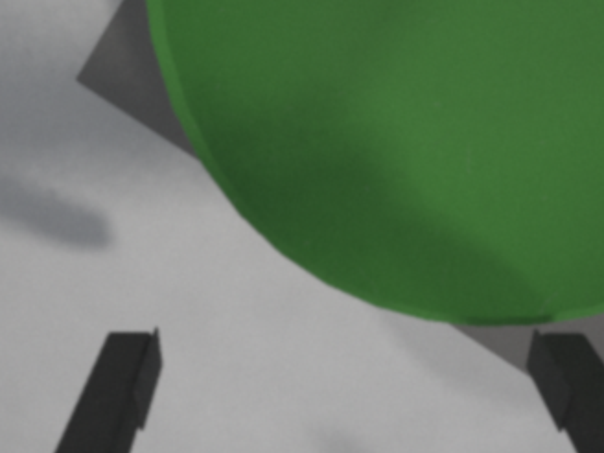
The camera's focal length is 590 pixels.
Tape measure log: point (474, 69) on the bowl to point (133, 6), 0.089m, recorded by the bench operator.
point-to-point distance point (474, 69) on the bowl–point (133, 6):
0.089m
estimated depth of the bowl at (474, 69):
0.154m
